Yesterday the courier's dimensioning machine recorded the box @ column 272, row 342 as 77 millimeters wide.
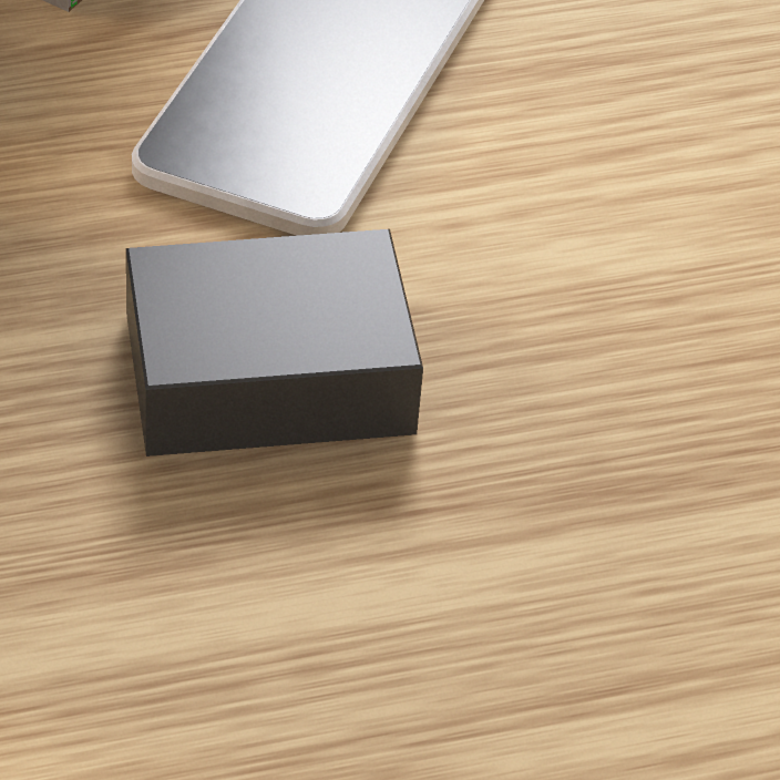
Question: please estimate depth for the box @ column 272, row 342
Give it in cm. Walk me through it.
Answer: True size = 7.7 cm (from the question)
Edges: (132, 352), (413, 330)
Size in pixels = √((413 - 132)² + (352 - 330)²) = 282 px
Focal length ≈ 2710 px
Distance = focal length × true size / size in pixels = 2710 × 7.7 / 282 = 74.0 cm
